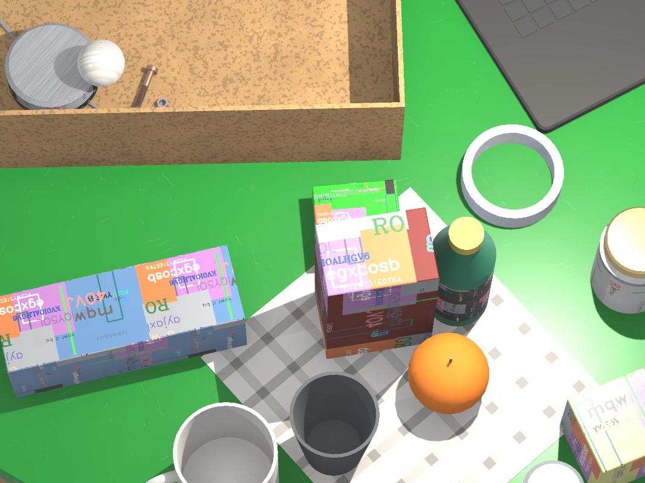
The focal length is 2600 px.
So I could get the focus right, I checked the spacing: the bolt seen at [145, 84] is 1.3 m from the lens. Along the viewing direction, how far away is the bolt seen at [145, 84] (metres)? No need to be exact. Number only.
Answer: 1.3
